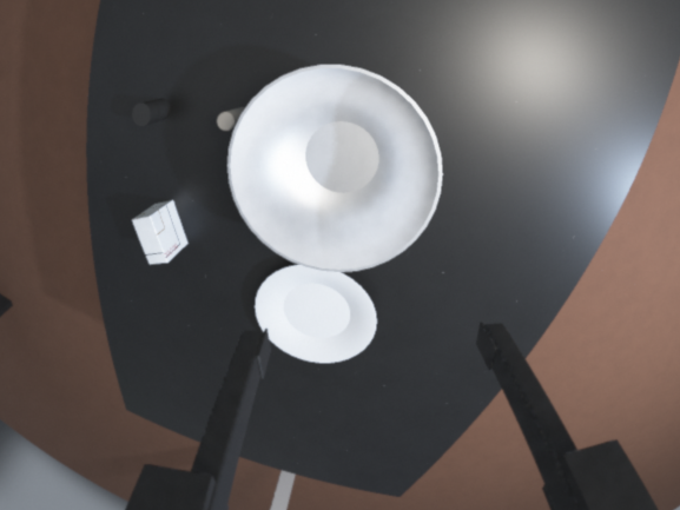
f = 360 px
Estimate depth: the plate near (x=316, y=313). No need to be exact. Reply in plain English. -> Estimated at 19in.
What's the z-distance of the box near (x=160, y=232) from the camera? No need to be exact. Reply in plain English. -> Maybe 16in.
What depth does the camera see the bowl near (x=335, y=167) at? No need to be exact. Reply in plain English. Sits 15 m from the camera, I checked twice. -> I think there's been a mix-up: it looks like 15in, not 15 m.
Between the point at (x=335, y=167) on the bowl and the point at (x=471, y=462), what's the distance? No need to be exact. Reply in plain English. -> About 73in apart.
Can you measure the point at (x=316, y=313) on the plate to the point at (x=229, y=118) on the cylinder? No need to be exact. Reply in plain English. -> approx 11in
